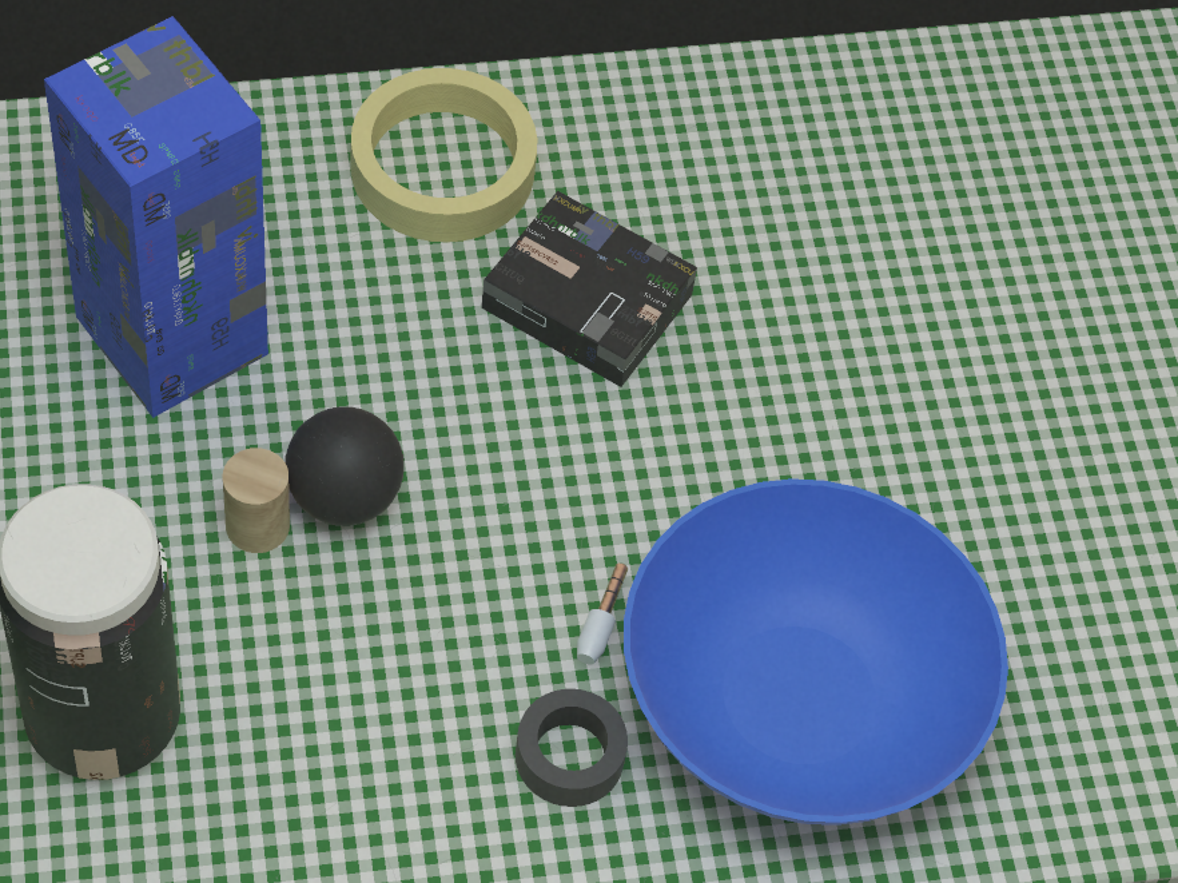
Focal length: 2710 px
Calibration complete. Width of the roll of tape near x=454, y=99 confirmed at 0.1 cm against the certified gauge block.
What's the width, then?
That 0.1 cm doesn't fit this picture. I'd estimate 0.1 m.
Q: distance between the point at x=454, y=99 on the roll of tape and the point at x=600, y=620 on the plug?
0.32 m
